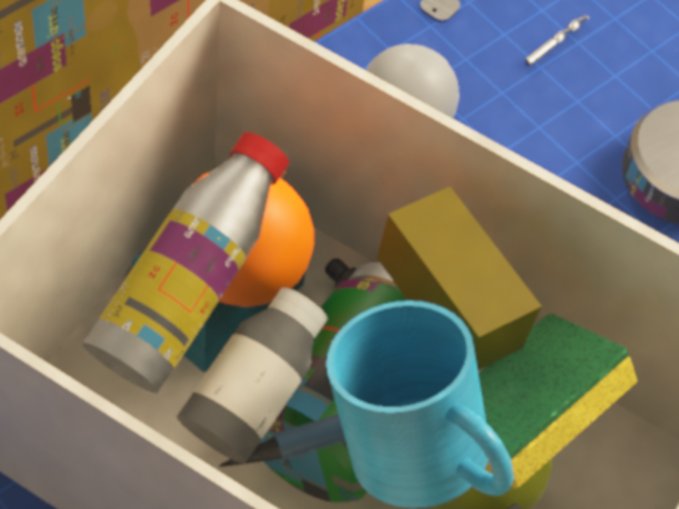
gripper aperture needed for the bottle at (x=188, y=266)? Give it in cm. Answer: approximately 4.5 centimetres
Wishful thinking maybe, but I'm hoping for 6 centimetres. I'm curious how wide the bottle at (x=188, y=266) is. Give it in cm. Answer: approximately 4.5 centimetres
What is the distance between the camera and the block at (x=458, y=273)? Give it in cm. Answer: approximately 90.4 centimetres
